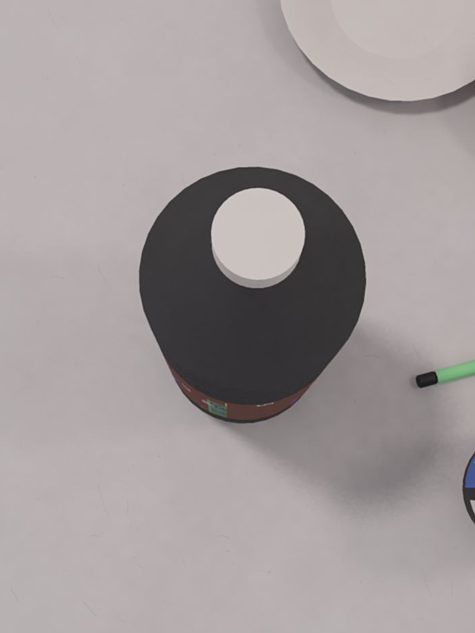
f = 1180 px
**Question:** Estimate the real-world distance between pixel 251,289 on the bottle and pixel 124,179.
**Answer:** approximately 322 mm

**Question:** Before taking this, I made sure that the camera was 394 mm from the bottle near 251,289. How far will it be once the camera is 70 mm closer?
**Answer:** 324 mm

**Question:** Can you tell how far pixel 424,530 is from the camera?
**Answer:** approximately 672 mm

